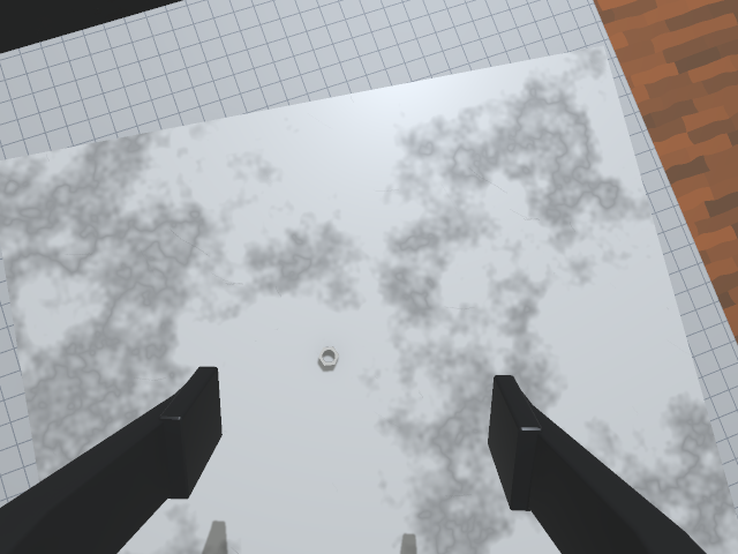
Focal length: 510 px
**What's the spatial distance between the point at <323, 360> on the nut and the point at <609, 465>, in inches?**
About 6.6 in

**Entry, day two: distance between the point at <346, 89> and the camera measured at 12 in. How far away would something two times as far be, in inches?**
24 in

